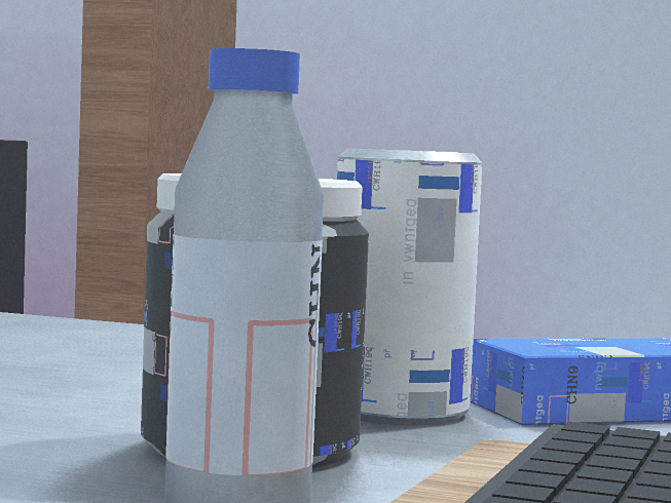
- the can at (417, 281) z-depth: 61 centimetres.
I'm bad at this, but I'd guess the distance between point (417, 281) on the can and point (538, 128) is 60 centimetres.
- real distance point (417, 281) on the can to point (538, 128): 453 centimetres.
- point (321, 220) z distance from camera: 46 centimetres.
